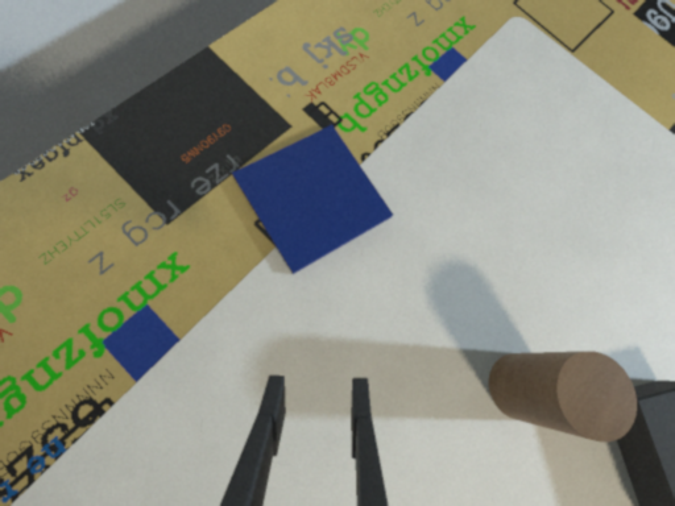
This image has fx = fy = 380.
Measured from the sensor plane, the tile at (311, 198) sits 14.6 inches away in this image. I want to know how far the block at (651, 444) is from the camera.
The camera is 12.5 inches from the block at (651, 444).
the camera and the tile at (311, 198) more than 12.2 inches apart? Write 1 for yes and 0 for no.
1
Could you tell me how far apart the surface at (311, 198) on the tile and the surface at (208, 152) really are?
It comes to 4.5 inches.
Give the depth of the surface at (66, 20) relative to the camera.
It's 19.8 inches away.
